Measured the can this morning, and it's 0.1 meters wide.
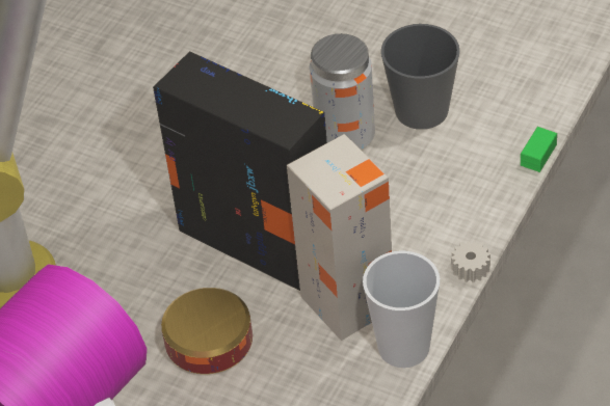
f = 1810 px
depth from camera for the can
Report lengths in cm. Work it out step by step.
Actual span = 10.0 cm (given)
Endpoints: (162, 330), (252, 330)
Span in pixels = 252 - 162 = 90 px
Distance = focal length × actual span / span in pixels = 1810 × 10.0 / 90 = 201.1 cm
